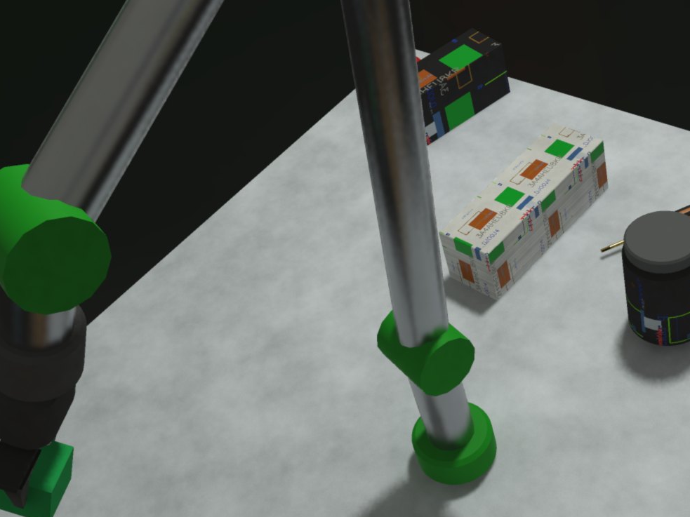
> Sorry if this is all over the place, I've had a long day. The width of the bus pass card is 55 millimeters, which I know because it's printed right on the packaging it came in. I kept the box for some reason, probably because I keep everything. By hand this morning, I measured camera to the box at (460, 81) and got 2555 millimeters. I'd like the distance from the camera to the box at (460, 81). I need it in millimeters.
Based on your figure, 2555 millimeters.
